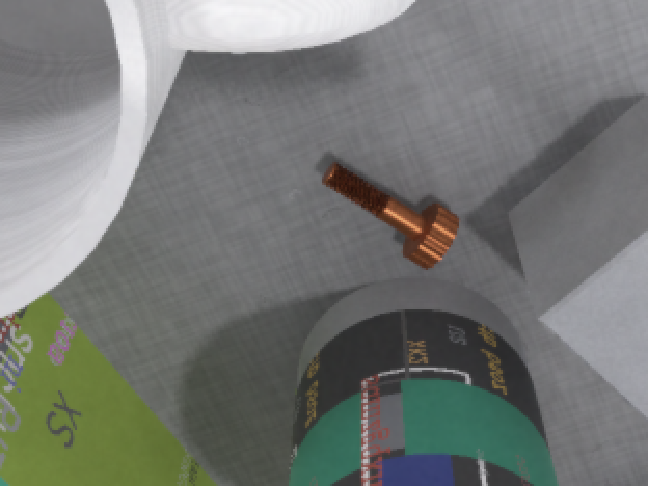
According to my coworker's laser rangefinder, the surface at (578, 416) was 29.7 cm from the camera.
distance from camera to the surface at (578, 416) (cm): 29.7
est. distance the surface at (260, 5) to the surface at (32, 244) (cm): 4.6
